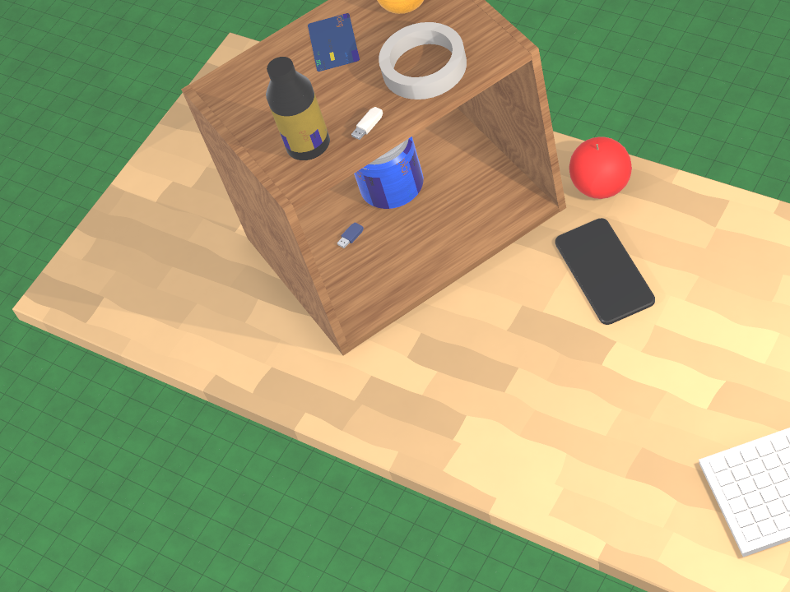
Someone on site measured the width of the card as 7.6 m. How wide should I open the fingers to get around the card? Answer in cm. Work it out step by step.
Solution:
7.6 m can't be right, so I'll go by the picture.
Depth: about 196.7 cm
Edges: (312, 47), (354, 37)
Span in pixels = sqrt((354 - 312)^2 + (47 - 37)^2) = 43 px
Focal length: about 1590 px
Physical span = depth * span in pixels / focal length = 196.7 * 43 / 1590 = 5.3 cm
